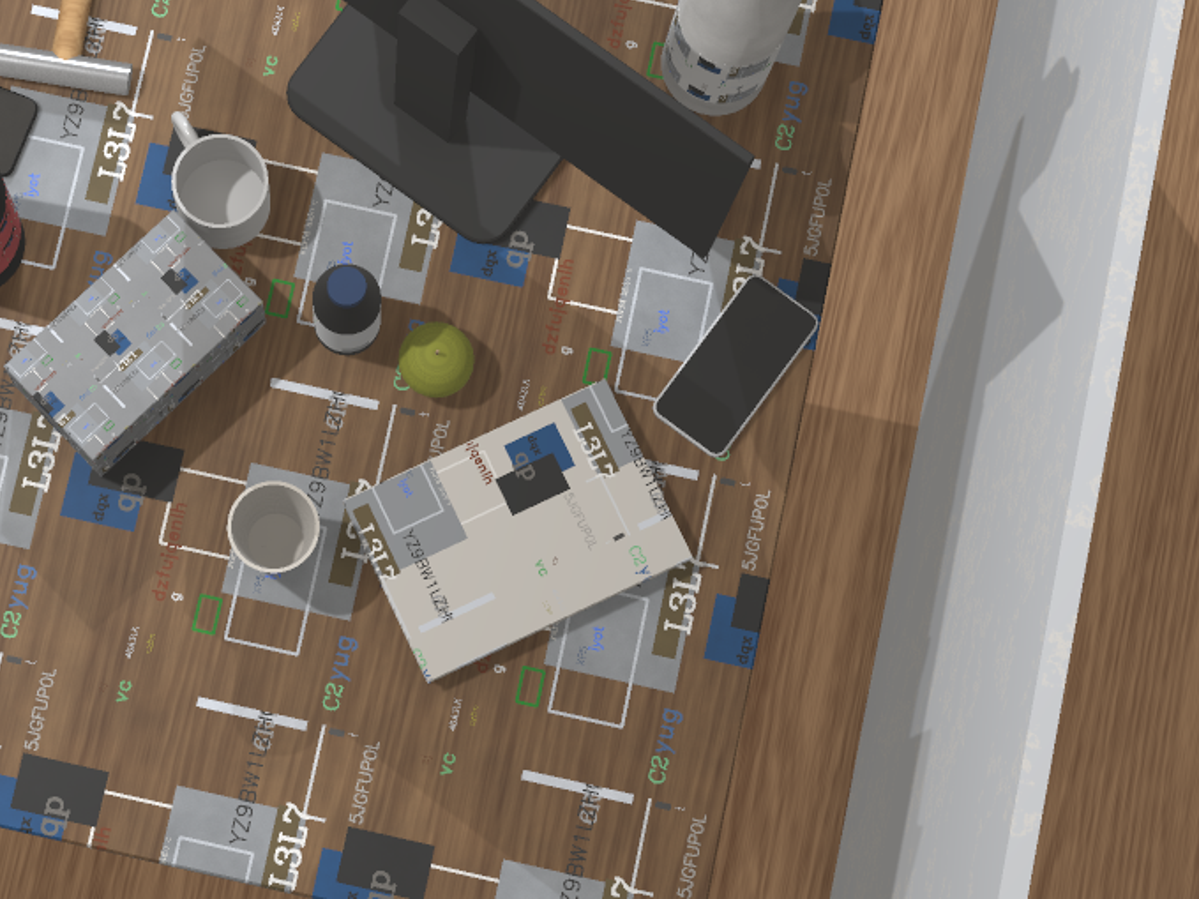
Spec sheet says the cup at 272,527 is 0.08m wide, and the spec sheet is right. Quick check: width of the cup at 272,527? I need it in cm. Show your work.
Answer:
Actual span = 8.0 cm (given)
So the width is 8.0 cm.
